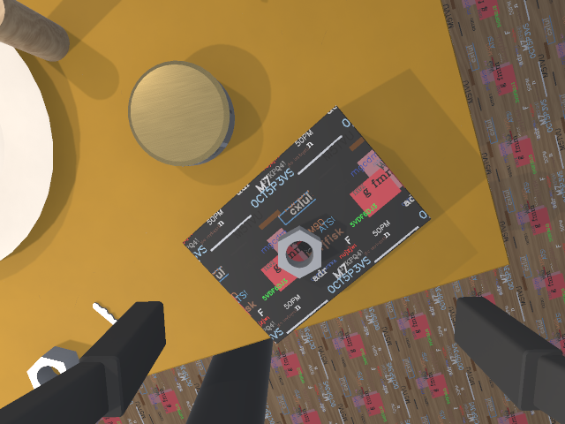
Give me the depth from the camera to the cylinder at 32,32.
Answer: Around 27.4 centimetres.
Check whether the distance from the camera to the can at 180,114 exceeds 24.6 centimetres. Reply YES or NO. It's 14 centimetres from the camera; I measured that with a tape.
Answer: NO.
